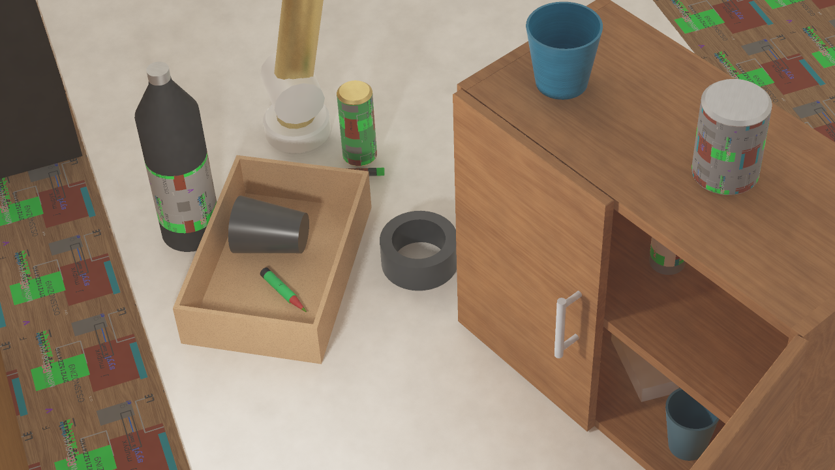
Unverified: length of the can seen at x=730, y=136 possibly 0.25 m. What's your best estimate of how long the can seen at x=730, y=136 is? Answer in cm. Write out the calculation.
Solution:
Distance from the camera ≈ 161.8 cm
Opposite edges: (723, 194), (739, 79)
Size in pixels = √((739 − 723)² + (194 − 79)²) = 116 px
Focal length ≈ 1510 px
Real size = distance from the camera × size in pixels ÷ focal length = 161.8 × 116 ÷ 1510 = 12.4 cm
